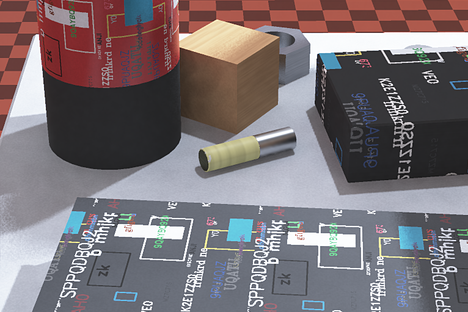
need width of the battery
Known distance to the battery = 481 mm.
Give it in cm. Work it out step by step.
Depth: about 48.1 cm (given)
Opposite edges: (244, 137), (250, 160)
Size in pixels = sqrt((250 - 244)^2 + (160 - 137)^2) = 24 px
Focal length: about 1080 px
Actual size = depth * size in pixels / focal length = 48.1 * 24 / 1080 = 1.1 cm
